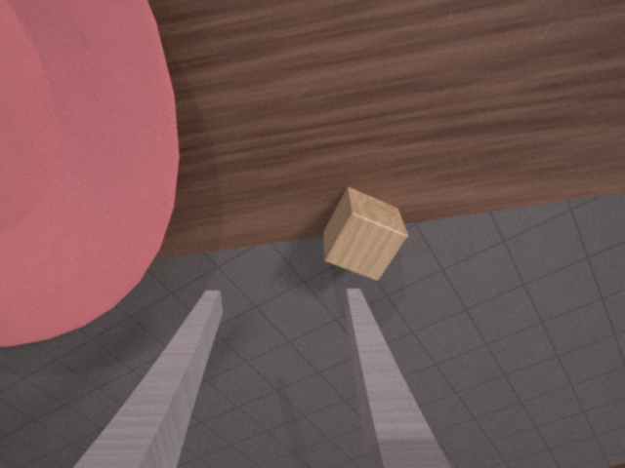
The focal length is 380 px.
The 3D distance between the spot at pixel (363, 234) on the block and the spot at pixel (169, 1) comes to 4.6 inches.
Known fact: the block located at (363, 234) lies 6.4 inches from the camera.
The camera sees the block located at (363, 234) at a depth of 6.4 inches.
